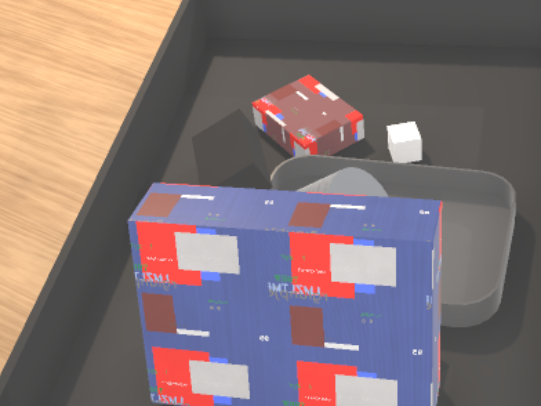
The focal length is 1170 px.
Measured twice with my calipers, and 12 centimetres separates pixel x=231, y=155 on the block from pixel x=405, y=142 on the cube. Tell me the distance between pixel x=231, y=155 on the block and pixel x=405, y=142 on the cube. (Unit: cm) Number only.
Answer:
12
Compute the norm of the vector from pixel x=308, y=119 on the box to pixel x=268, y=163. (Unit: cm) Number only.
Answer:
4.2
